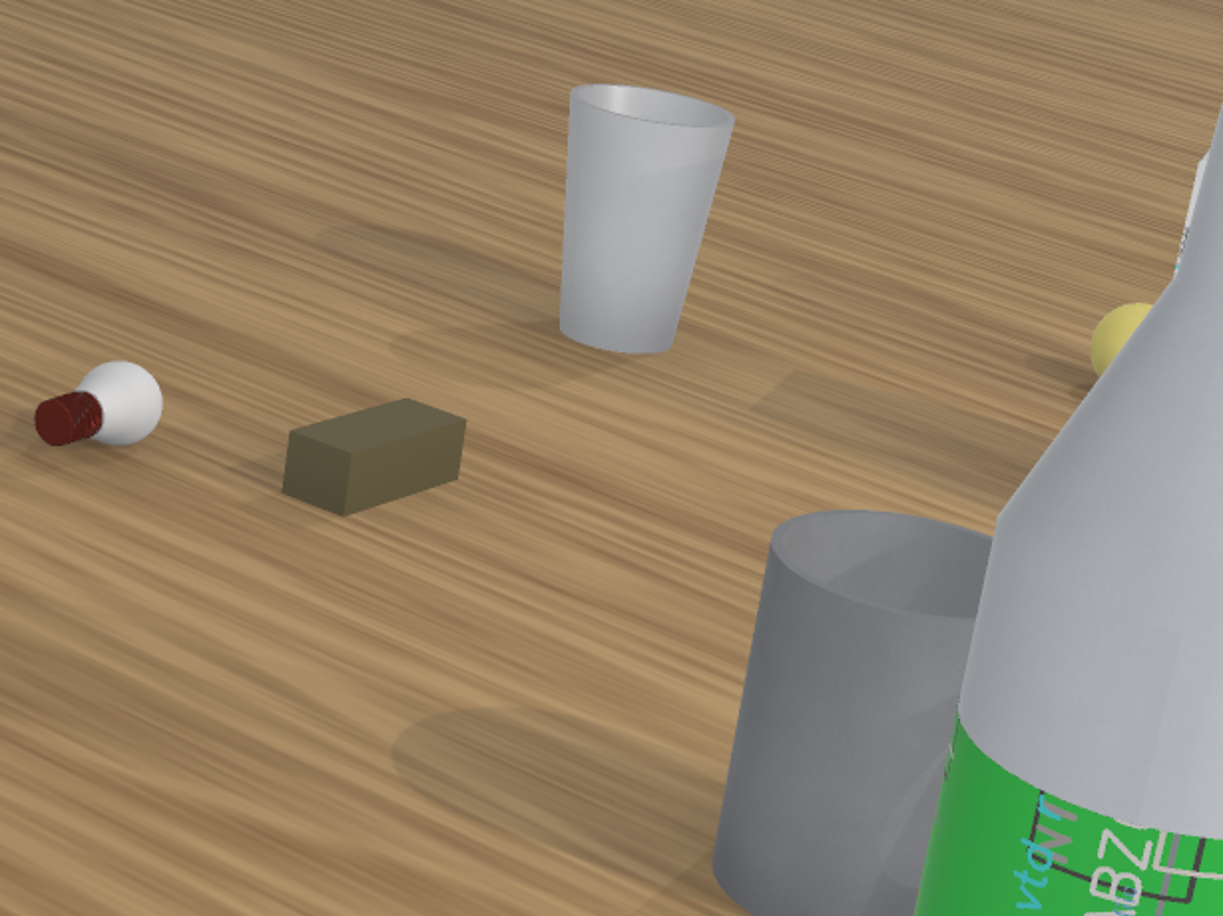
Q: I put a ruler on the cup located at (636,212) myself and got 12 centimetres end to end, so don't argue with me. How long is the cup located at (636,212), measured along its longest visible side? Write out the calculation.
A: Actual span ≈ 12.0 cm (given)
So the length is 12.0 cm.
